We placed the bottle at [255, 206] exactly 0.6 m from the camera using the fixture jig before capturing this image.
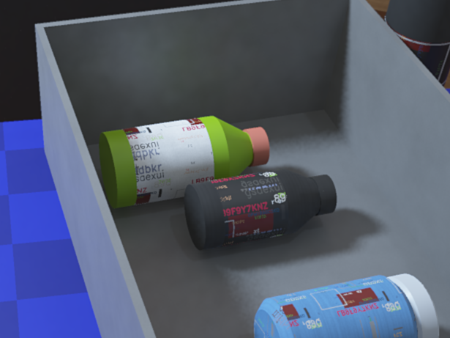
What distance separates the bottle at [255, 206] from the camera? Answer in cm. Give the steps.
Depth: about 60.0 cm (your figure)
There's nothing to calculate: the depth is 60.0 cm.
